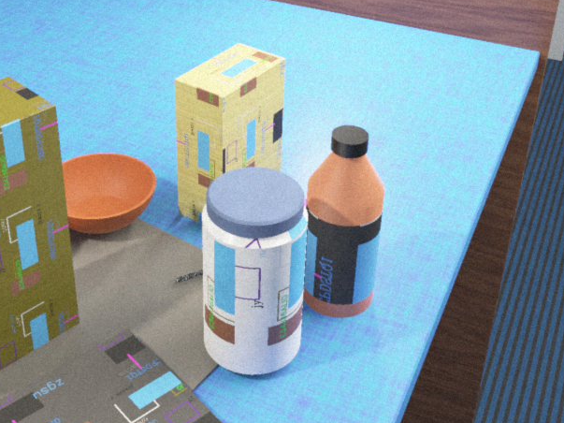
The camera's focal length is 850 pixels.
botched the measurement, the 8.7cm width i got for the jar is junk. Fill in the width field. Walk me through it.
Depth ≈ 63.9 cm
Edges: (203, 270), (304, 270)
Size in the image = 304 - 203 = 101 px
Actual size = depth · size in the image / focal length = 63.9 · 101 / 850 = 7.6 cm
